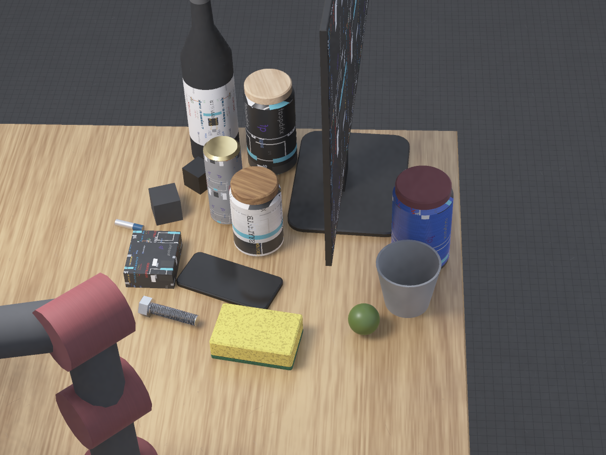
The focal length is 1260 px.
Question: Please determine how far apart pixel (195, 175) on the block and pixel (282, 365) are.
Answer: about 1.2 ft

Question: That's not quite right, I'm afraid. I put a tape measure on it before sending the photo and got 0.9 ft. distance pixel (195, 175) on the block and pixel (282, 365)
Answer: 0.9 ft

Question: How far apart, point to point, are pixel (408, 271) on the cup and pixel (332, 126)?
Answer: about 0.8 ft

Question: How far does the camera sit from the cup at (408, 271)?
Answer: about 4.2 ft

